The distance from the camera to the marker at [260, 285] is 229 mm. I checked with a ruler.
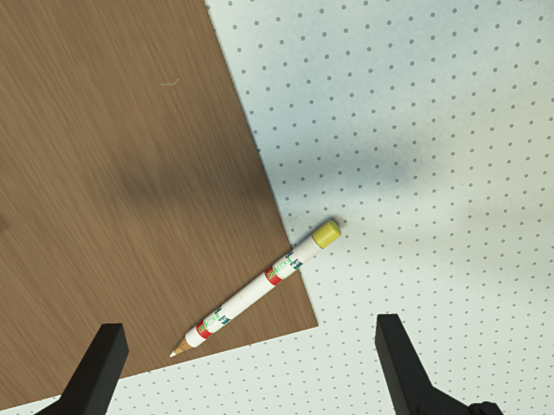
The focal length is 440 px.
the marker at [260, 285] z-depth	229 mm
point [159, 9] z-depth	178 mm
